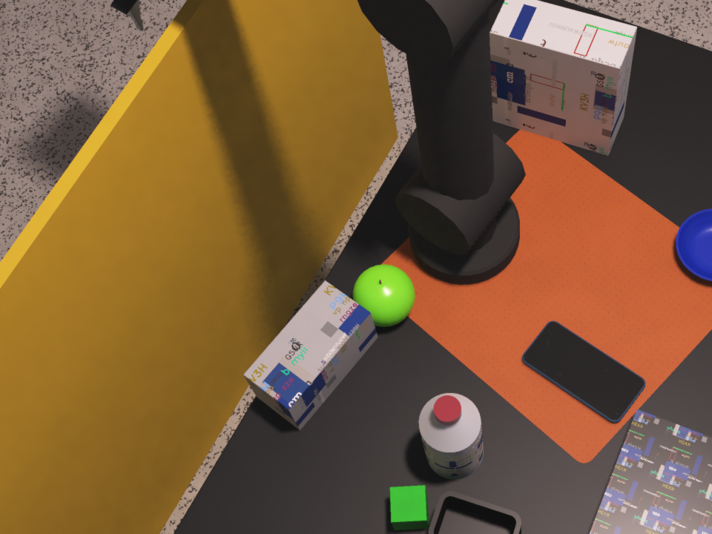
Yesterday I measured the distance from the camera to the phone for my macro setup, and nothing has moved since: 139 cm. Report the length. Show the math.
Depth ≈ 139.0 cm, as given
Endpoints: (535, 338), (632, 404)
Span in the image = √((632 - 535)² + (404 - 338)²) = 117 px
Focal length ≈ 1160 px
Real span = depth · span in the image / focal length = 139.0 · 117 / 1160 = 14.0 cm
